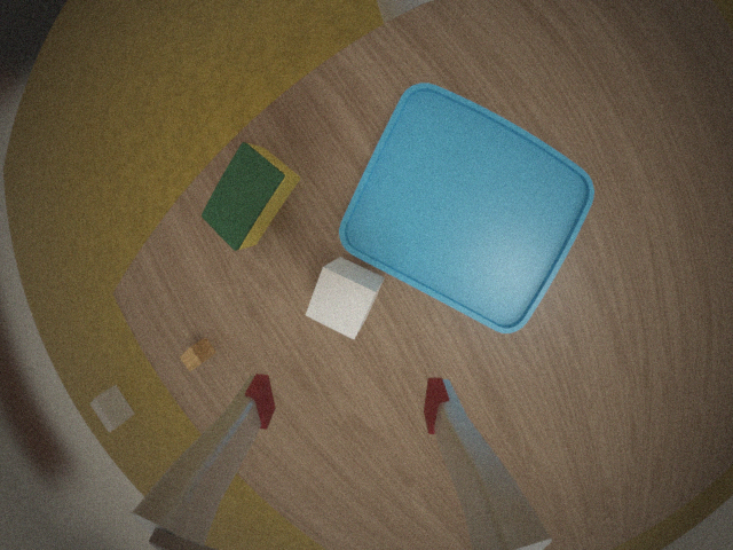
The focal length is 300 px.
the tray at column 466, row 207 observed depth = 24.1 cm
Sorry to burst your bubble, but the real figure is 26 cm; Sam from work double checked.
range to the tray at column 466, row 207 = 26 cm
